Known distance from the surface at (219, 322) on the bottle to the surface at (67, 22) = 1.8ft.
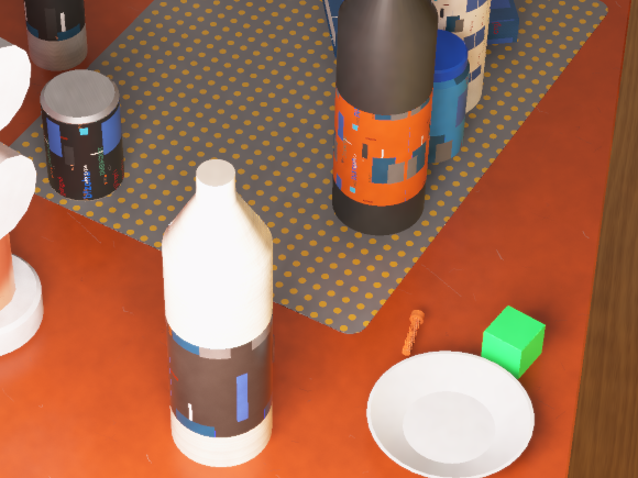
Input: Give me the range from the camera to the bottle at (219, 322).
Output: 5.7ft
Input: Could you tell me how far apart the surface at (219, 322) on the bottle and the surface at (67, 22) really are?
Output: 1.8ft
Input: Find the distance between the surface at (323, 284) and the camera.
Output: 6.6ft
